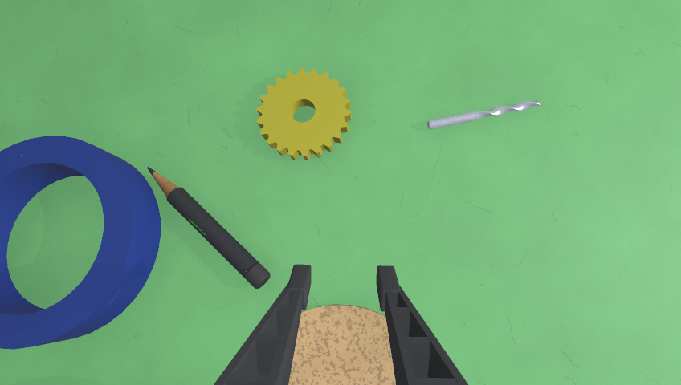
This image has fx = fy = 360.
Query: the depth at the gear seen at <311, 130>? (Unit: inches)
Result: The camera is separated from the gear seen at <311, 130> by 7.8 in.
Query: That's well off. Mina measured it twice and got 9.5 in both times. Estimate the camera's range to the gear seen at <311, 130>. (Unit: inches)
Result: The distance between the lens and the gear seen at <311, 130> is 9.5 in.
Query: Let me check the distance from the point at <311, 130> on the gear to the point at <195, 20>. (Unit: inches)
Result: In the real scene, the point at <311, 130> on the gear and the point at <195, 20> are separated by 5.4 in, point to point.
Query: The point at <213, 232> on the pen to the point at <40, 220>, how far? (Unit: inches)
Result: Between the point at <213, 232> on the pen and the point at <40, 220>, the distance is 5.2 in.
